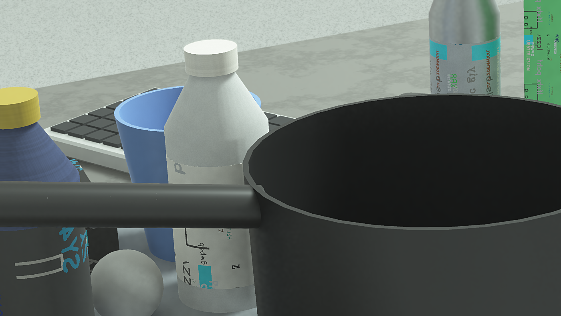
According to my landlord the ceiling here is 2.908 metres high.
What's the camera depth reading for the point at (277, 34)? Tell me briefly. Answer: Looks like 4.939 metres.
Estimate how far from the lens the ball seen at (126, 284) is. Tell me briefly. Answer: Approximately 0.902 metres.
